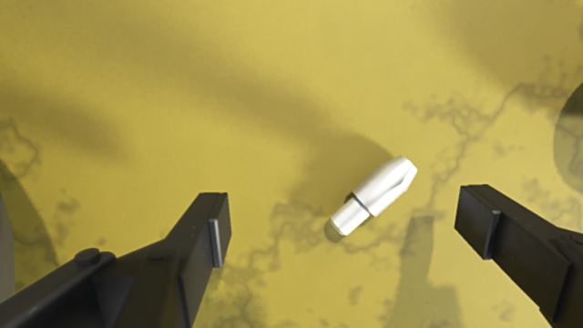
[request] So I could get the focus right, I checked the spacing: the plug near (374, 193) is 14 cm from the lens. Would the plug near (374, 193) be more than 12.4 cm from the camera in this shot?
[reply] Yes
